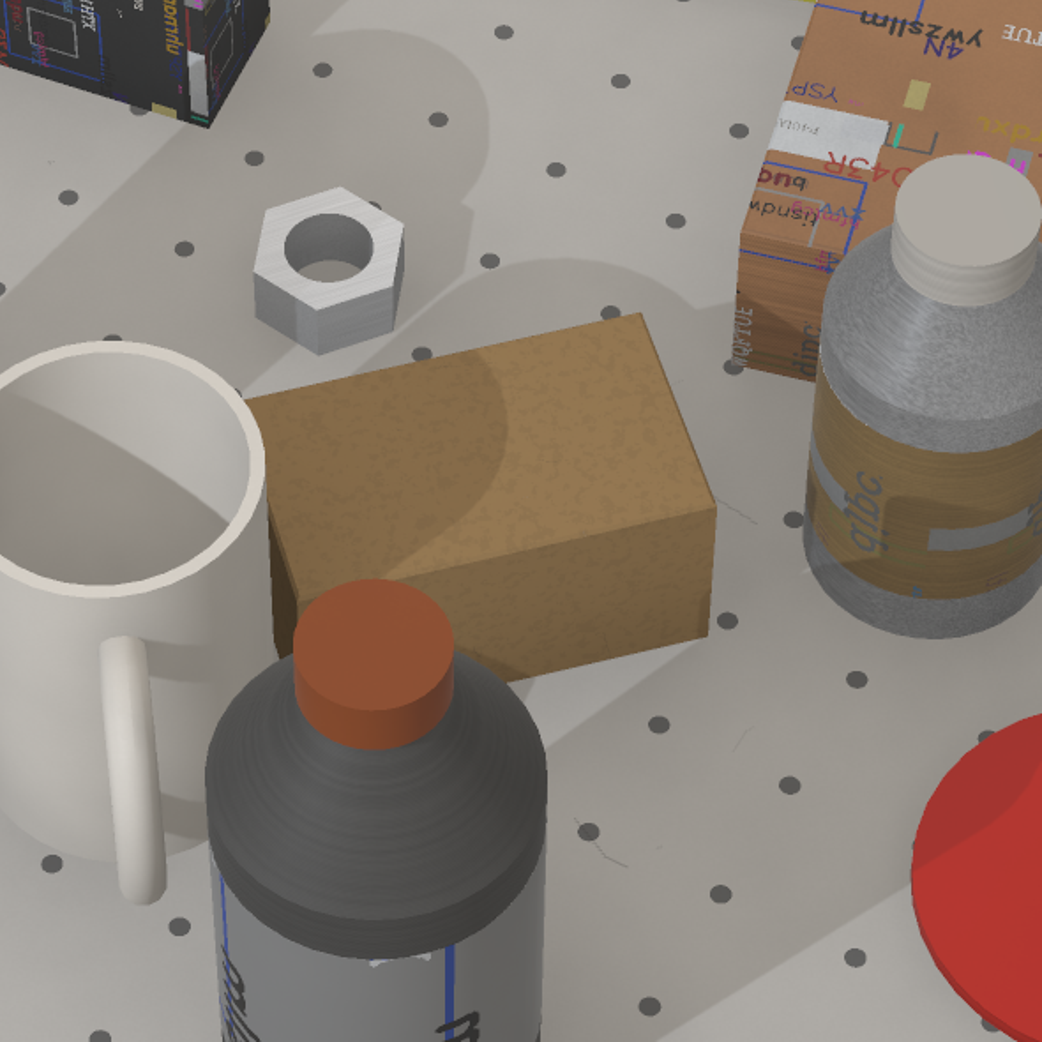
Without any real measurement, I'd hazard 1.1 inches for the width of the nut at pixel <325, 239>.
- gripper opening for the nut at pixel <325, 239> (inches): 1.3
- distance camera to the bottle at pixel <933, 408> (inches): 42
